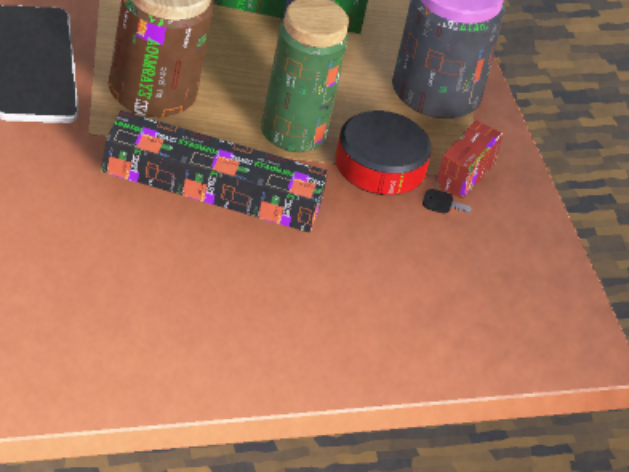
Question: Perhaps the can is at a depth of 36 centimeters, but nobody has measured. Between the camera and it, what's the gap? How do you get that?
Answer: Actual size ~ 8.4 cm
Opposite edges: (338, 141), (428, 164)
Apparent size = sqrt((428 - 338)**2 + (164 - 141)**2) = 93 px
Focal length ~ 3170 px
Depth = focal length * actual size / apparent size = 3170 * 8.4 / 93 = 286.3 cm
